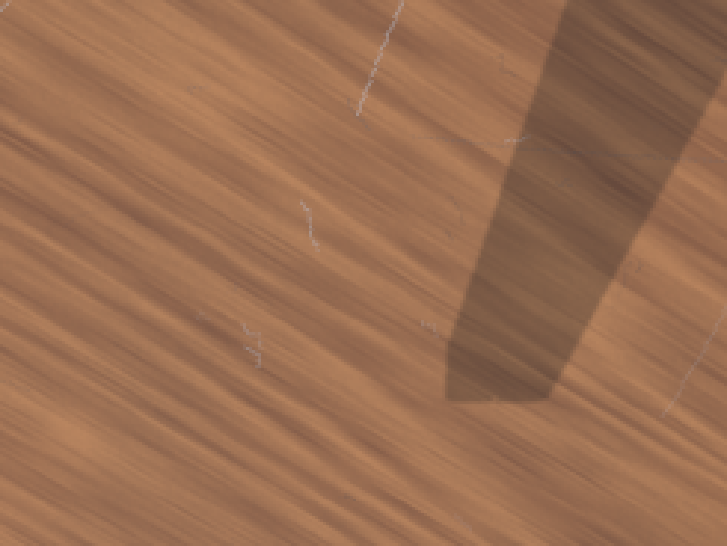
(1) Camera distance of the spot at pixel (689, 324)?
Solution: approx. 18.3 centimeters
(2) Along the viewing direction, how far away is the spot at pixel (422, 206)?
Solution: approx. 17.7 centimeters
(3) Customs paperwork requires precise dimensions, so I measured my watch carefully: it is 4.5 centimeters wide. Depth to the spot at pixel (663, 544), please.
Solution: approx. 18.8 centimeters
